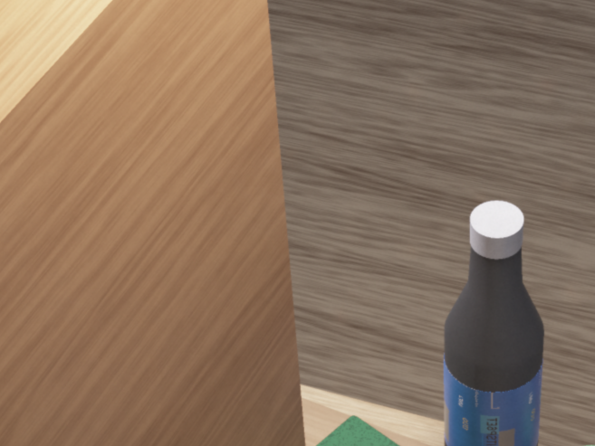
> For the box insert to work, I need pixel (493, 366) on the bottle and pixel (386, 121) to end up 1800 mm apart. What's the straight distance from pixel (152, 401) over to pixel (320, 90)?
2086 mm
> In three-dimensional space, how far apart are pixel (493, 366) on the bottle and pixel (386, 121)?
1756 mm
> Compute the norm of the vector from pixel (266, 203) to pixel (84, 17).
219 mm
